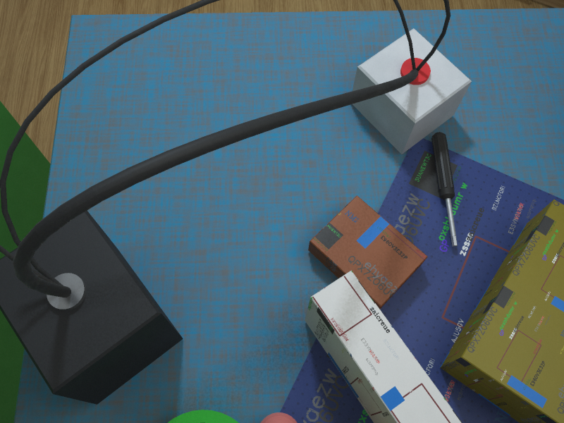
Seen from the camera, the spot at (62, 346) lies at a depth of 0.413m.
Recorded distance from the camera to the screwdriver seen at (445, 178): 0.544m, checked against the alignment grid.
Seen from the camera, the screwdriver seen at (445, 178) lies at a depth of 0.544m.
